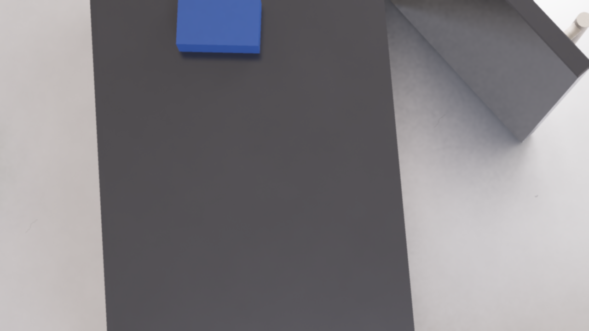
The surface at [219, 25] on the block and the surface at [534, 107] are 270 mm apart.
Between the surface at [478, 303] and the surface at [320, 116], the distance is 291 mm.
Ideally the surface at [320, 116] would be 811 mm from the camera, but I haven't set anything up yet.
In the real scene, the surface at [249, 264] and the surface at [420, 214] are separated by 276 mm, point to point.
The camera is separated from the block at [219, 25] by 793 mm.
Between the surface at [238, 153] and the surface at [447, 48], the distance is 284 mm.
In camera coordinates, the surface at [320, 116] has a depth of 801 mm.
